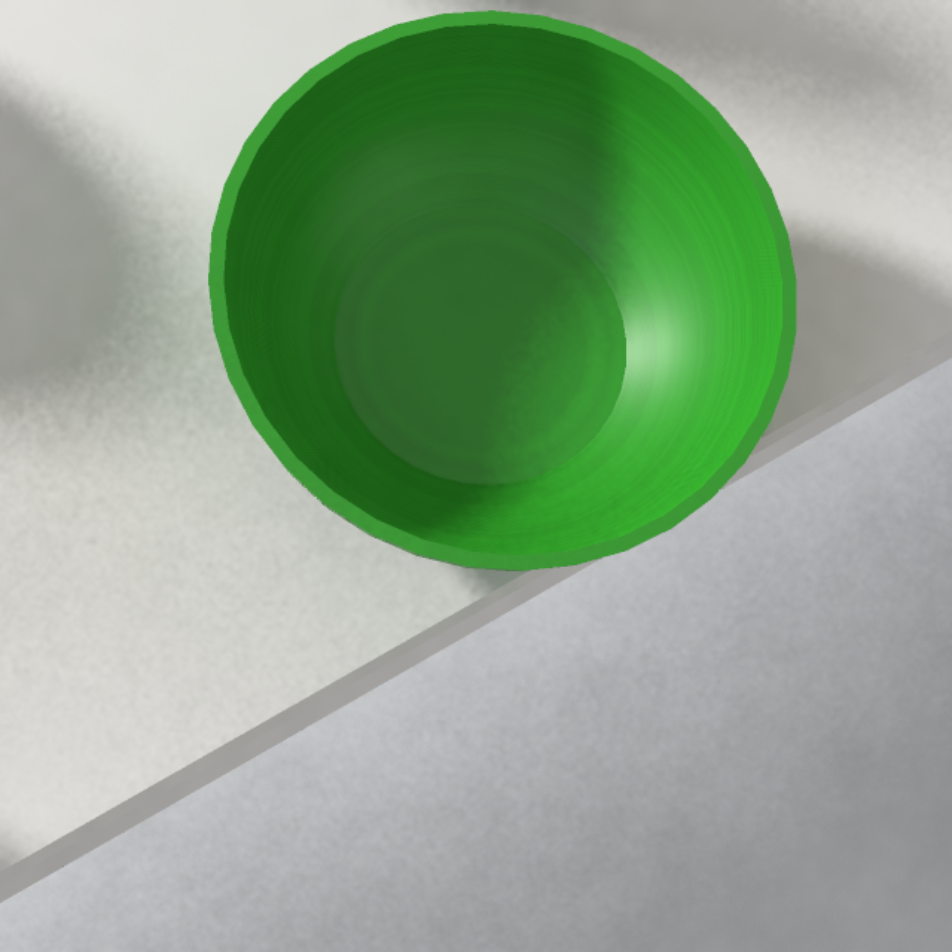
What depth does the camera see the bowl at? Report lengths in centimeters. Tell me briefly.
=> 51.1 centimetres.
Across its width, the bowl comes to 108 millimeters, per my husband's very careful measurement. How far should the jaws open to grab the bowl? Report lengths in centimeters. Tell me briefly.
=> 10.8 centimetres, going by the figure you gave.
